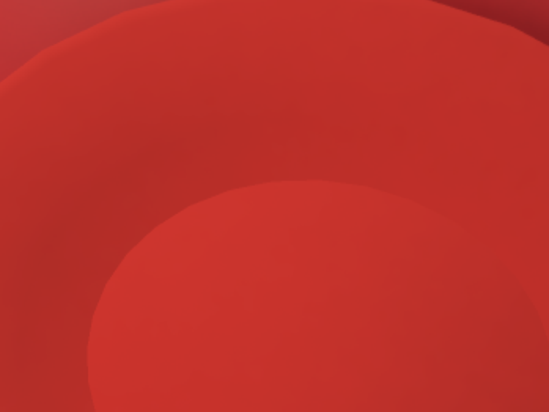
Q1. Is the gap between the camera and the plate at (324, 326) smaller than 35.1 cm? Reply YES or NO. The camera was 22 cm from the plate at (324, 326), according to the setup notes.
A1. YES.

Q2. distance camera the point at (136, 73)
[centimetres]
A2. 18.4

